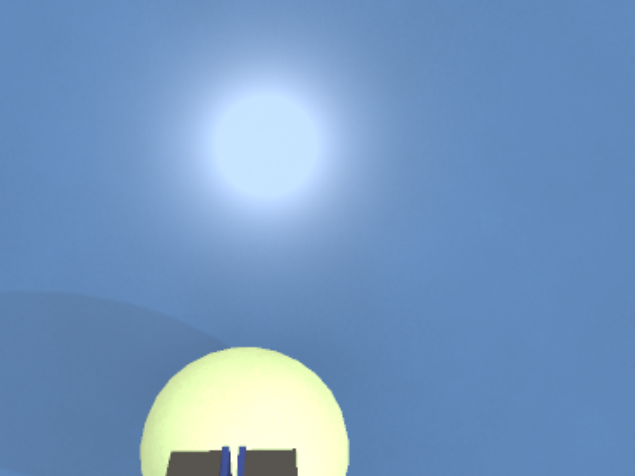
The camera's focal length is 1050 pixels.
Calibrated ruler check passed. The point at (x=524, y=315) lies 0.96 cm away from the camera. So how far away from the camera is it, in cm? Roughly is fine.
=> It looks closer to 24 cm, so I'd double-check that 0.96 cm.
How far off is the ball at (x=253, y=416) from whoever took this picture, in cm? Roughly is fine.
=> 20 cm
